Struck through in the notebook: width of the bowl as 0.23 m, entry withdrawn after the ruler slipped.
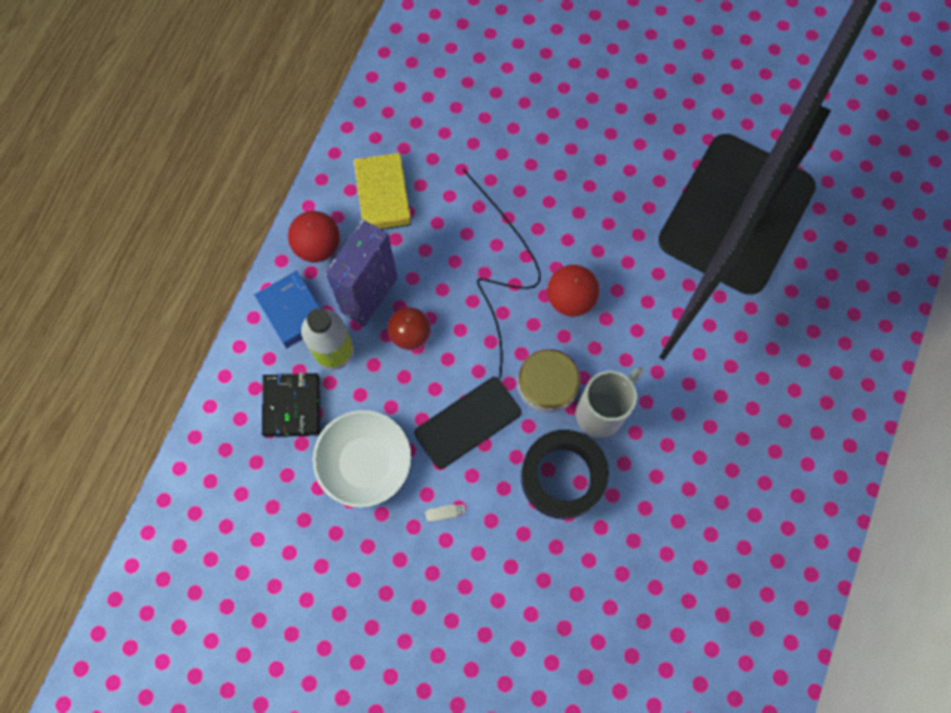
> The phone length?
approximately 0.14 m
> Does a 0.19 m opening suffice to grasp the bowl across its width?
yes
